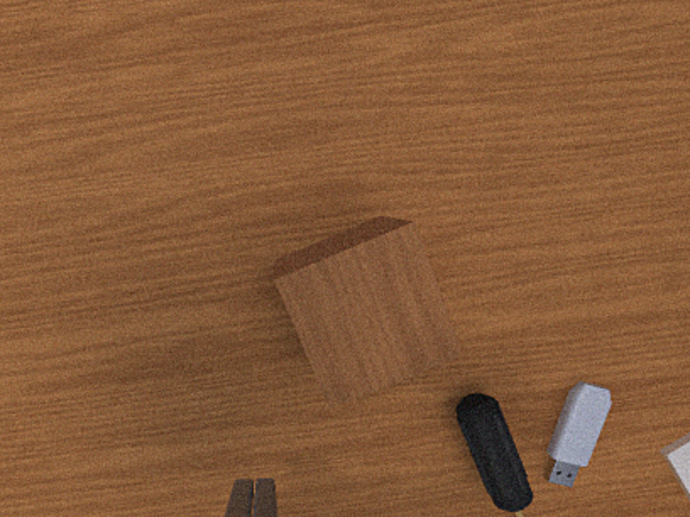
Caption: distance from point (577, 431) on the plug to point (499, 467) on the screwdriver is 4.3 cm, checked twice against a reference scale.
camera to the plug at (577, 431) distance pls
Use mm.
about 230 mm
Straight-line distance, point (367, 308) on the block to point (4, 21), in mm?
about 182 mm
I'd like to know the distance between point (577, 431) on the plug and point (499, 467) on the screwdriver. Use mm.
43 mm
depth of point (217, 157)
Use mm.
about 196 mm
